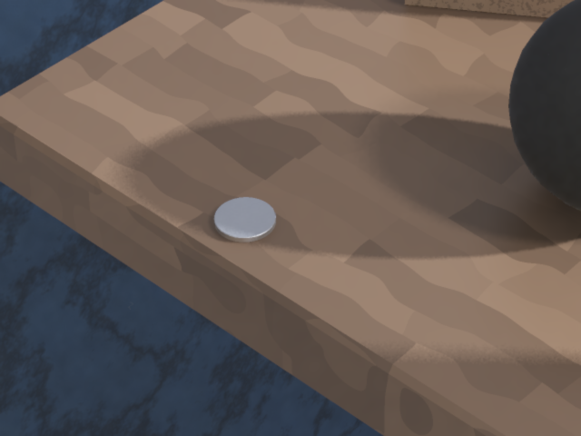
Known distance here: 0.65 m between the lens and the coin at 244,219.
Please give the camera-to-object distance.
0.65 m

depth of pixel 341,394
approximately 0.624 m

